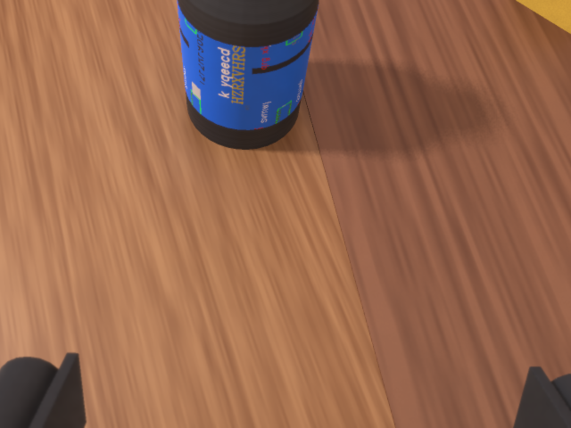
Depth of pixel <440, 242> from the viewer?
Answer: 24.6 cm.
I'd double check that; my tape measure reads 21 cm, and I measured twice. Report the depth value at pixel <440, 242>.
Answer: 21 cm.
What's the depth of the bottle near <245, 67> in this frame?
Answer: 18.2 cm.
